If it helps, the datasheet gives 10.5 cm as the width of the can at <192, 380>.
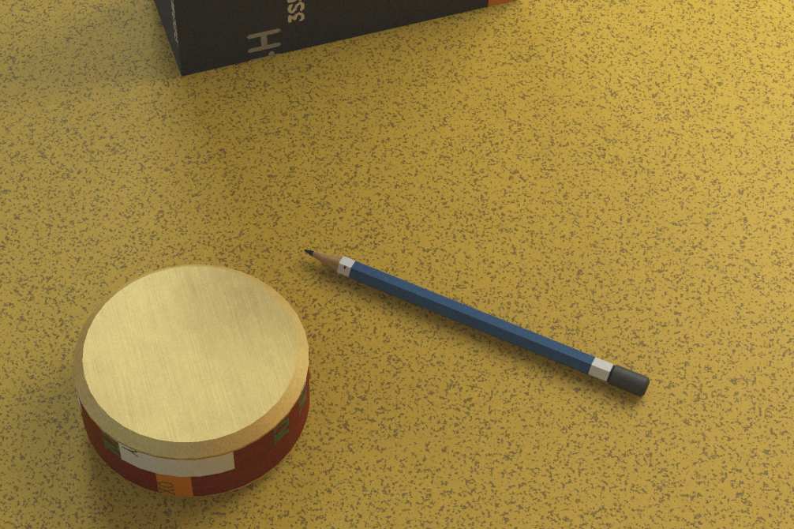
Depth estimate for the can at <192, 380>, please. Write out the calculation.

Physical size = 10.5 cm (from the question)
Endpoints: (74, 383), (309, 378)
Size in the image = sqrt((309 - 74)^2 + (383 - 378)^2) = 235 px
Focal length ≈ 1590 px
Depth = focal length * physical size / size in the image = 1590 * 10.5 / 235 = 71.0 cm
